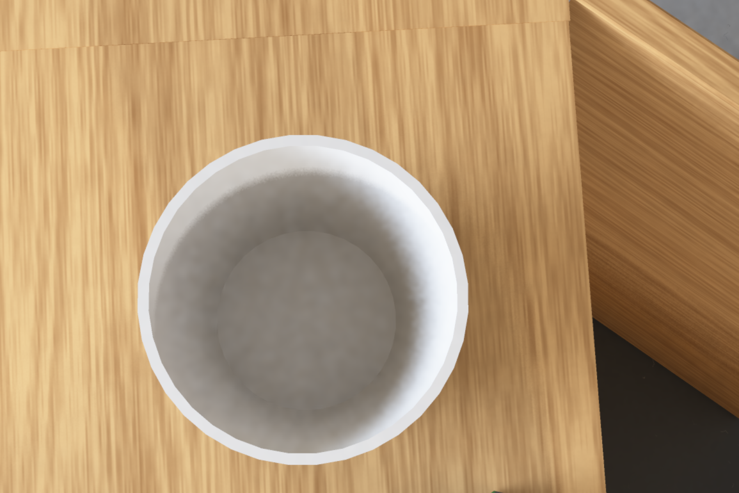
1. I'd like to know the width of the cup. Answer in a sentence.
It's about 8.9 centimetres across.
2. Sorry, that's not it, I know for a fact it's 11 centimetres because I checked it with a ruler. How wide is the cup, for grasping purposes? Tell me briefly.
11 centimetres wide.
